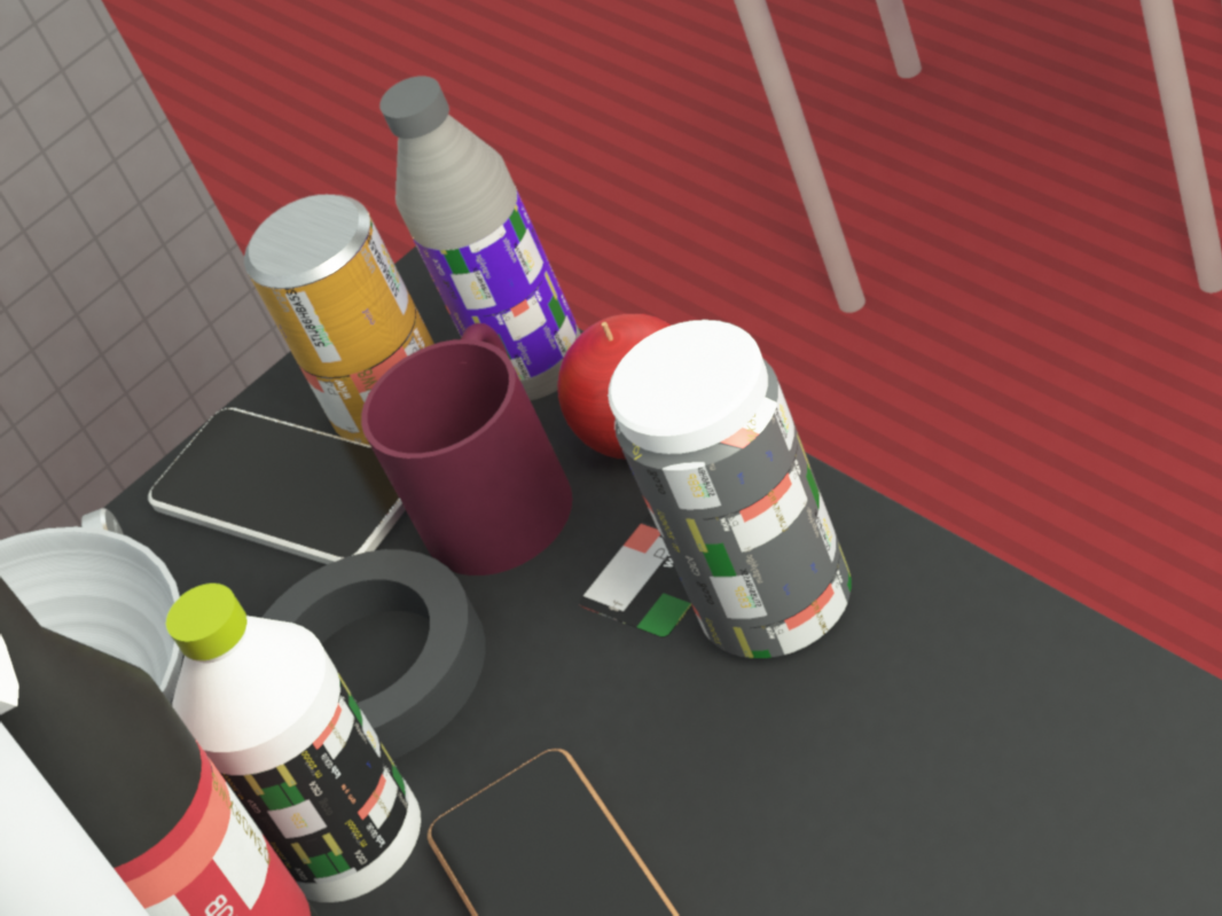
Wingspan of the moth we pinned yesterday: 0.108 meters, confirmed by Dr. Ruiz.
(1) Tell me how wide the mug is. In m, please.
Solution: 0.074 meters
